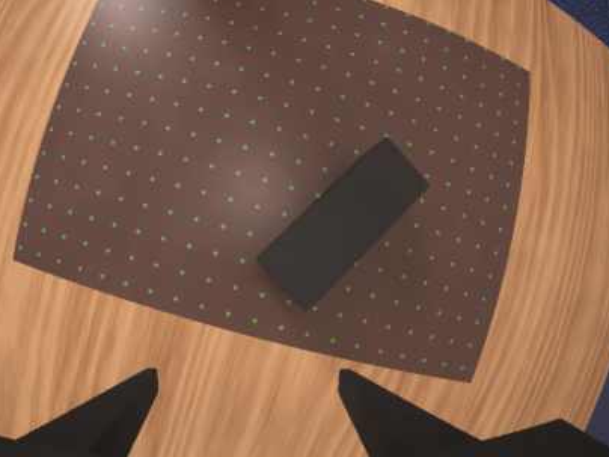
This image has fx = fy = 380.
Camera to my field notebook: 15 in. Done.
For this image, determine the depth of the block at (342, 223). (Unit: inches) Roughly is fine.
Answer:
Close to 8 in.
